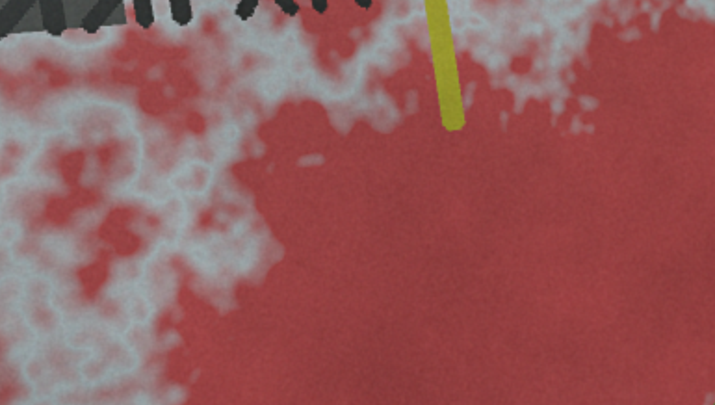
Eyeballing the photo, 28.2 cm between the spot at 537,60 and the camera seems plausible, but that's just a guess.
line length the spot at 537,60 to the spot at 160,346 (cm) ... 12.9
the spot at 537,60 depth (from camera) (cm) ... 23.6
